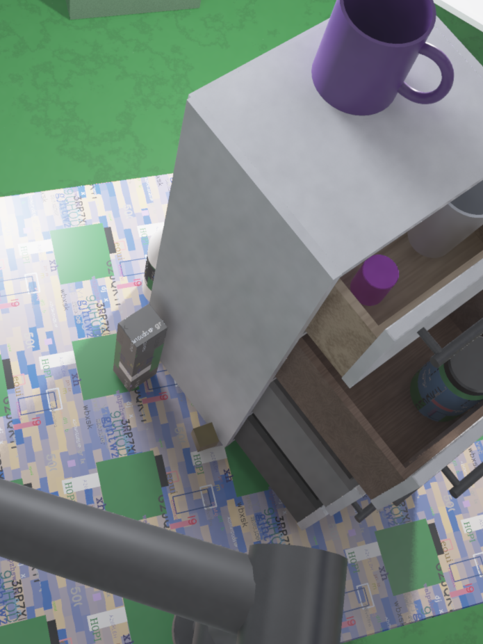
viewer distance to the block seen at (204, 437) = 1203 millimeters
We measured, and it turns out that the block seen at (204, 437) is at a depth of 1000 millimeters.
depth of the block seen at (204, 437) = 1000 millimeters
